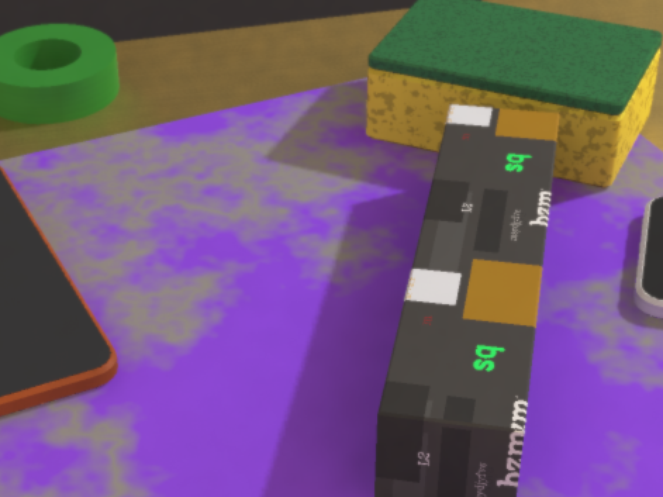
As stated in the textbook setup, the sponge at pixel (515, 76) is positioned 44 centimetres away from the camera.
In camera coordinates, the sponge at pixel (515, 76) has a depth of 44 centimetres.
